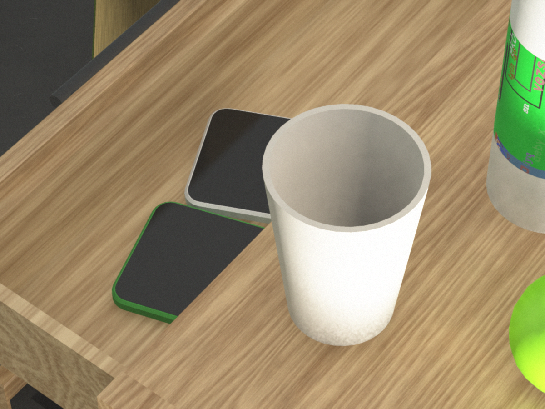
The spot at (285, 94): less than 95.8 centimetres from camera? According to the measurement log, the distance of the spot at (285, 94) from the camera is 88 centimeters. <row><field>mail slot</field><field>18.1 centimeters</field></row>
yes
